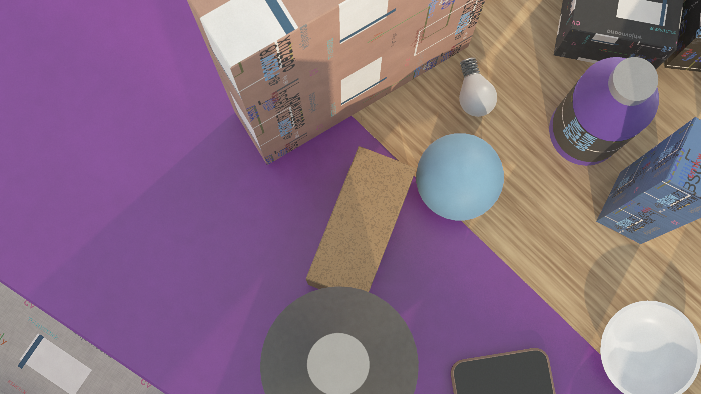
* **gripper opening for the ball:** 6.5 centimetres
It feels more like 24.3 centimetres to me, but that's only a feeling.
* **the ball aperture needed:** 6.5 centimetres
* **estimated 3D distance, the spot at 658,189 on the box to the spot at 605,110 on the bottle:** 7.6 centimetres
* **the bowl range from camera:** 81.5 centimetres
